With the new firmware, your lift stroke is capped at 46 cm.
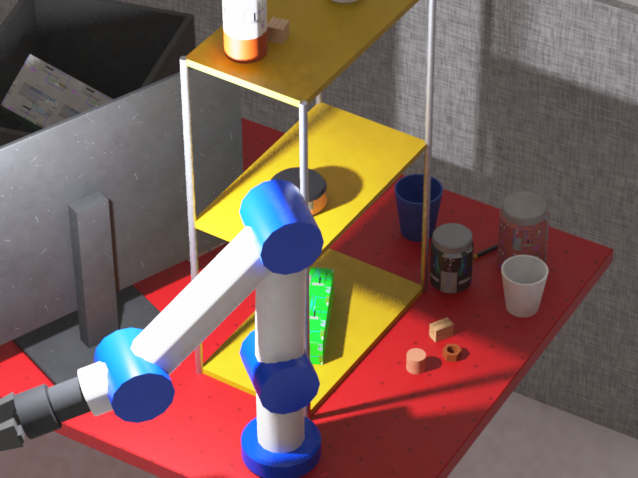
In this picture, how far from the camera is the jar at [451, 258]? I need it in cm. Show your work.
True size ≈ 11.1 cm
Endpoints: (450, 293), (452, 223)
Size in the image = √((452 - 450)² + (293 - 223)²) = 70 px
Focal length ≈ 2360 px
Depth = focal length × true size / size in the image = 2360 × 11.1 / 70 = 374.2 cm
